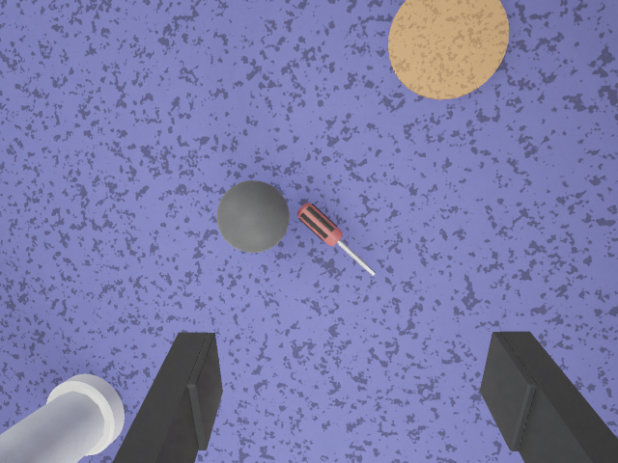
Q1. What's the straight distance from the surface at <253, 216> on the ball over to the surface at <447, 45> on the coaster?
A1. I'd say 22.5 centimeters.

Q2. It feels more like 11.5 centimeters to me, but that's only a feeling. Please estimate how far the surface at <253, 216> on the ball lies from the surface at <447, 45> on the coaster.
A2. Straight line: 22.5 centimeters.

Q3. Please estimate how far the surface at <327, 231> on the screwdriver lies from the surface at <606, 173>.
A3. Roughly 24.3 centimeters in a straight line.

